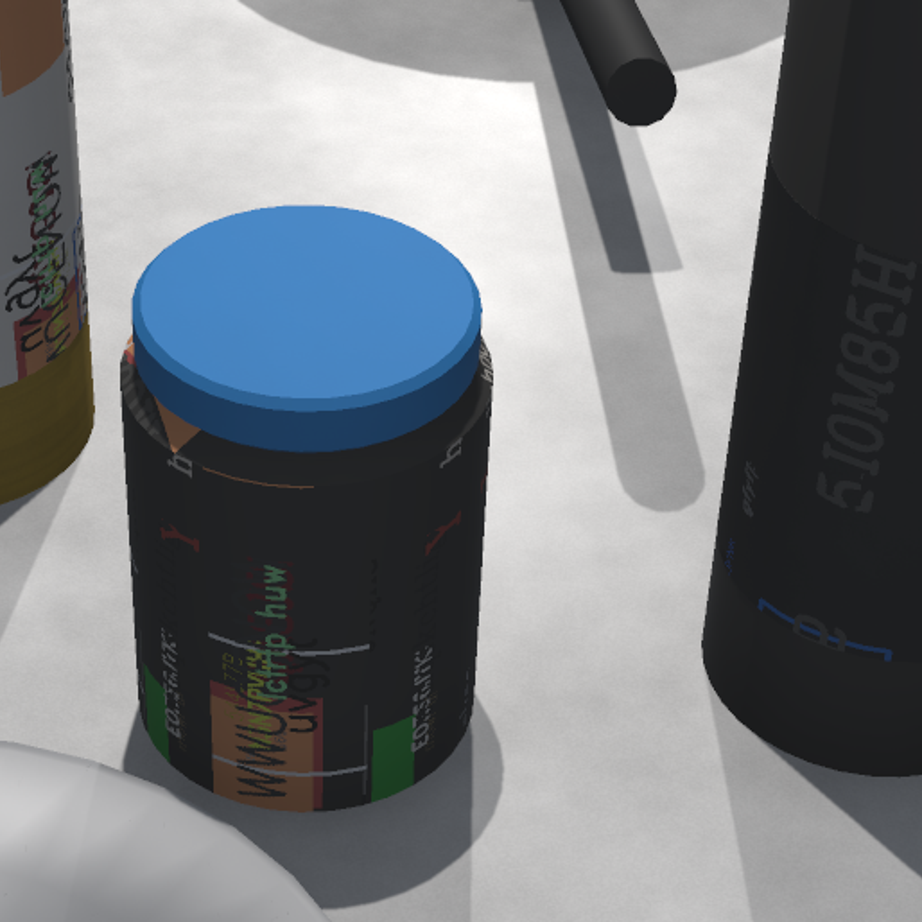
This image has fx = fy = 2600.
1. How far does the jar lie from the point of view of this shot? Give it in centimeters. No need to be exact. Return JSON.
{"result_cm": 57}
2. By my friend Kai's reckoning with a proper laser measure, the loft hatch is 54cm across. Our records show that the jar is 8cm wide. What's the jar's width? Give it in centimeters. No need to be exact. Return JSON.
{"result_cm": 8}
